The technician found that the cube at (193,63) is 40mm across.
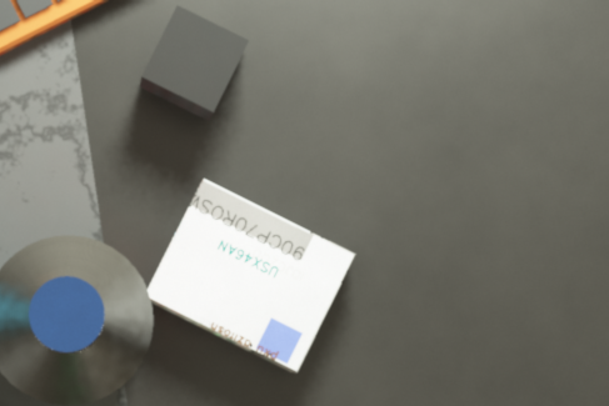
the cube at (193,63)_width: 40mm
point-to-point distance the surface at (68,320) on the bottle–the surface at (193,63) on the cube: 304mm
